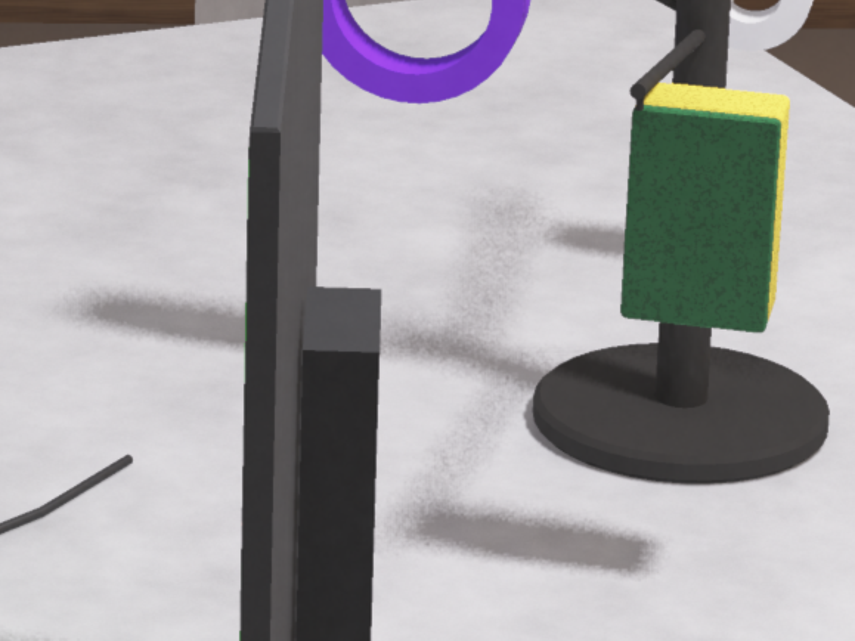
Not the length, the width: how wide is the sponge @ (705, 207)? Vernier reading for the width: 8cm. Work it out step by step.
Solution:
Physical size ≈ 8.0 cm, as given
Answer: 8.0 cm
